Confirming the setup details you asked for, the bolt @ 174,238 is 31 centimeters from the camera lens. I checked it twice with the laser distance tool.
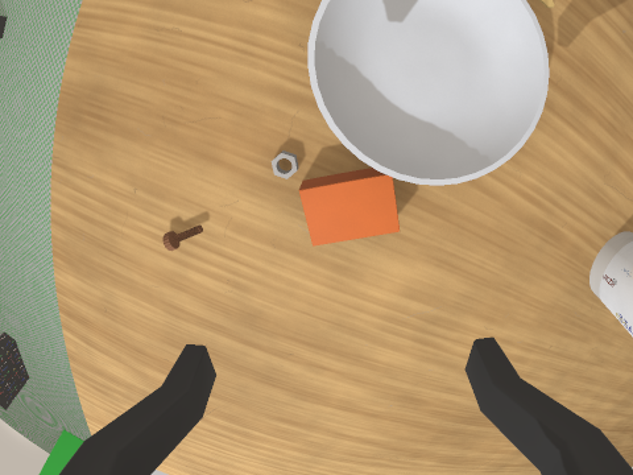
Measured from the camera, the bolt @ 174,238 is 31 centimeters away.
